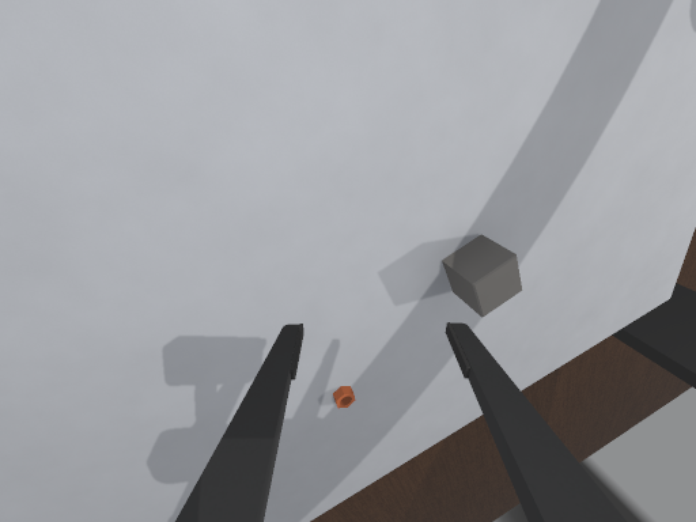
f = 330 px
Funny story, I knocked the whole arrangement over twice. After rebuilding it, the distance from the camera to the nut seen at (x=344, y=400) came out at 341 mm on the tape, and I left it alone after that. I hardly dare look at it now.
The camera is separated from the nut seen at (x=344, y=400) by 341 mm.
